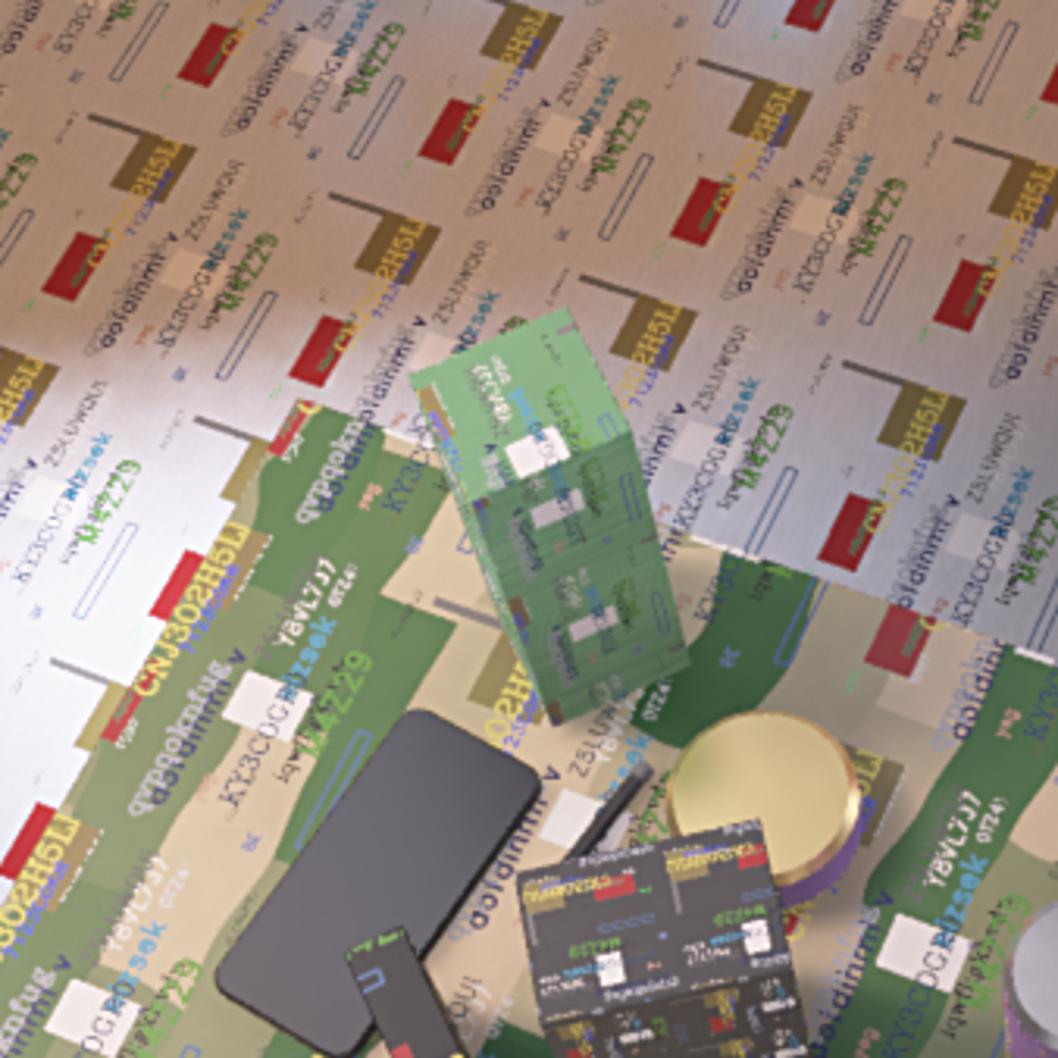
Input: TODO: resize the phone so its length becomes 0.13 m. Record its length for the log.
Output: Looks like 0.16 m.
